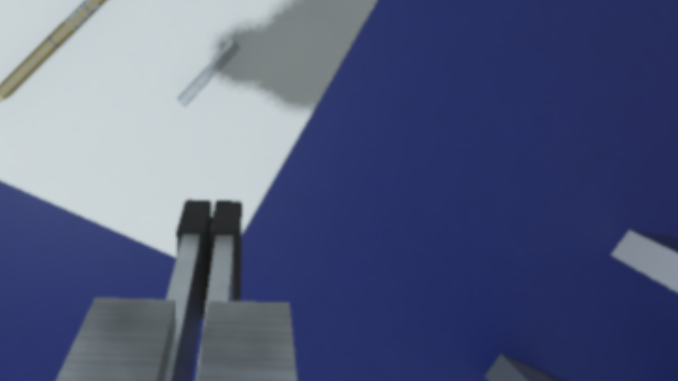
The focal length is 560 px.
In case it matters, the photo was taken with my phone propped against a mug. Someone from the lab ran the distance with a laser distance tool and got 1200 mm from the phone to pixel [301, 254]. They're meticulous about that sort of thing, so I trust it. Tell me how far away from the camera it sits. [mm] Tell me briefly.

It's 1200 mm away.

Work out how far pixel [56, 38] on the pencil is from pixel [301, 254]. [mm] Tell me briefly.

I get 918 mm.

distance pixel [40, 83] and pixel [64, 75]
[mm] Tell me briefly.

I get 16 mm.

